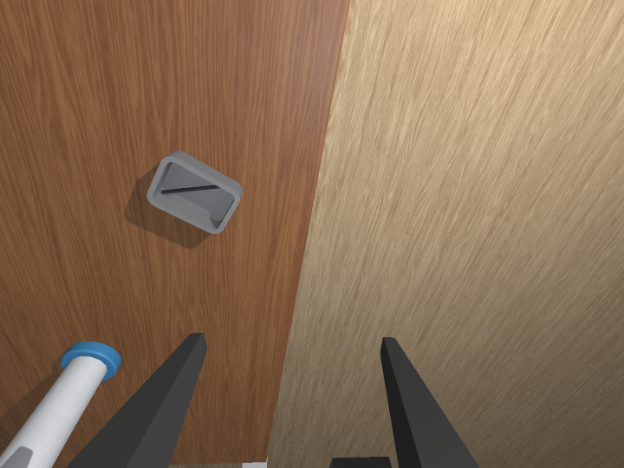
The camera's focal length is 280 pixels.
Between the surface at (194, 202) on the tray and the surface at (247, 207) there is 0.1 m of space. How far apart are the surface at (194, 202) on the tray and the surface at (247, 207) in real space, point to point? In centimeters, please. 10
